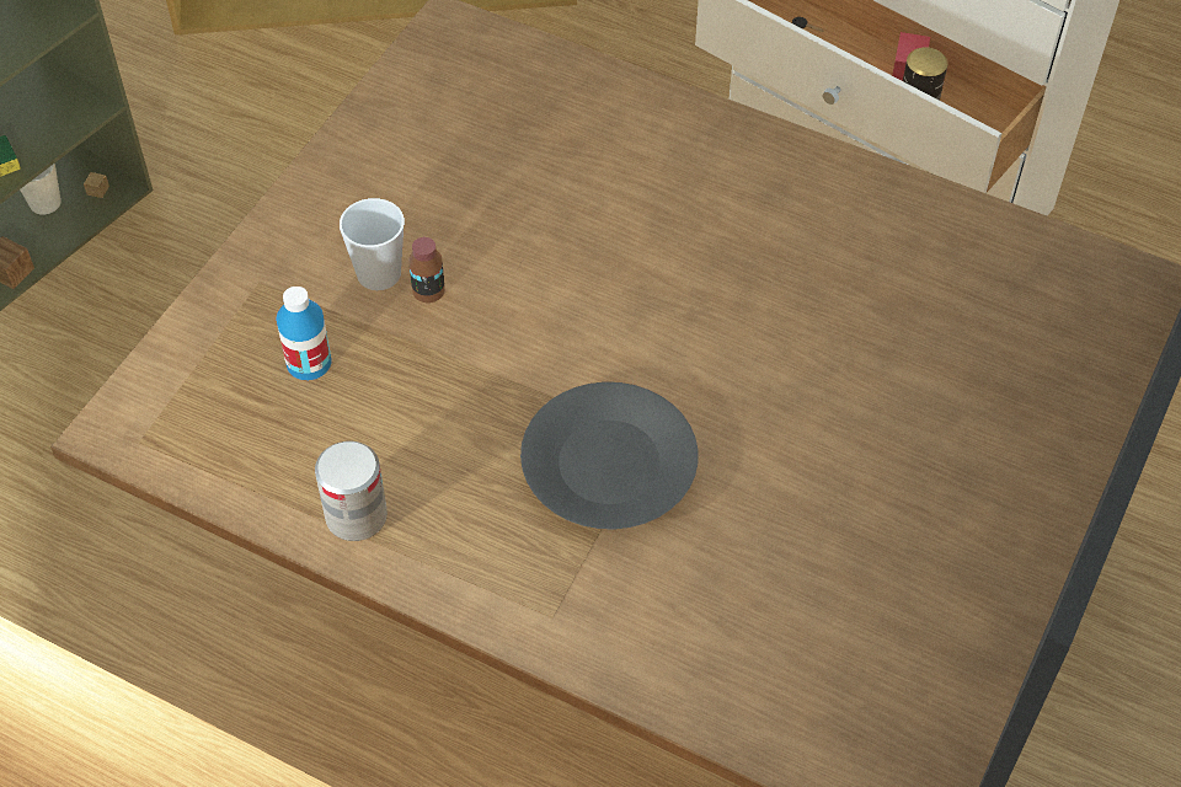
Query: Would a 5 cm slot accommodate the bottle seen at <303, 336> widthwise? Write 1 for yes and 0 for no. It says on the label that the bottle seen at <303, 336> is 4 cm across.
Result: 1
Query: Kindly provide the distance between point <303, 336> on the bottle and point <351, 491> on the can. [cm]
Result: It comes to 18 cm.
